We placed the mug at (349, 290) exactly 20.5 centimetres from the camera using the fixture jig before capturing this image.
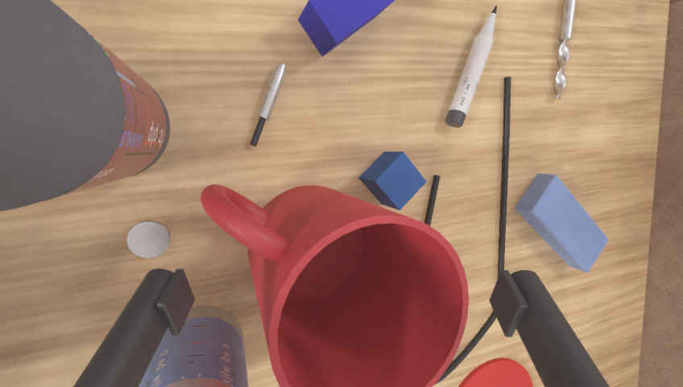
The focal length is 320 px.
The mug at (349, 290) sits 20.5 centimetres from the camera.
